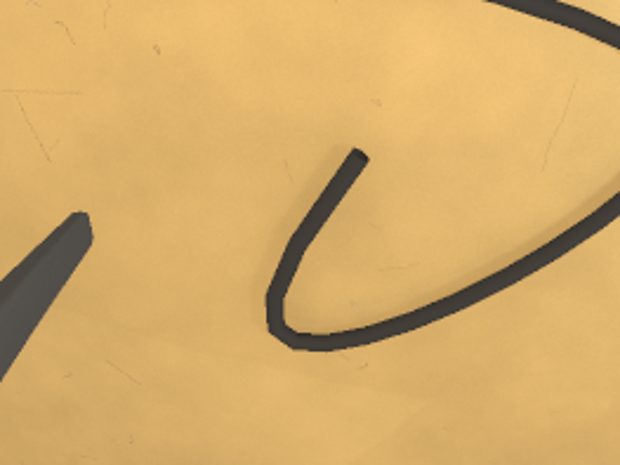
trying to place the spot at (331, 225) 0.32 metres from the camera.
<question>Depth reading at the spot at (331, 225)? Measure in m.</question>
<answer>approx. 0.24 metres</answer>
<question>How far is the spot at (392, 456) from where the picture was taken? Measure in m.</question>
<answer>approx. 0.29 metres</answer>
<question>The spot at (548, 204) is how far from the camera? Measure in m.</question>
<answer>approx. 0.22 metres</answer>
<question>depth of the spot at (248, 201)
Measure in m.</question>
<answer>approx. 0.23 metres</answer>
